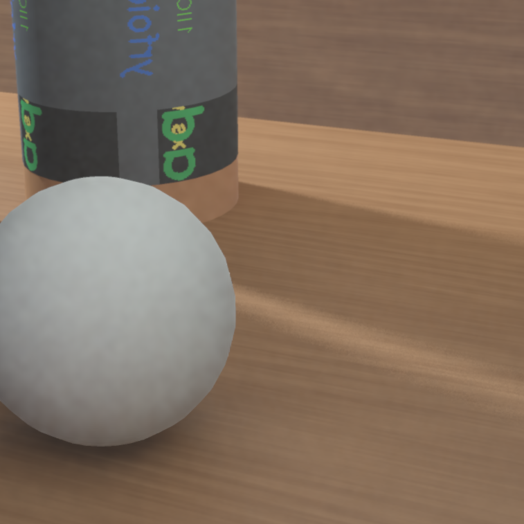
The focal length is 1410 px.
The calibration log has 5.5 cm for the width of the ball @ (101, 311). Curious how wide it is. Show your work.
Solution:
Actual size = 5.5 cm (your figure)
Answer: 5.5 cm
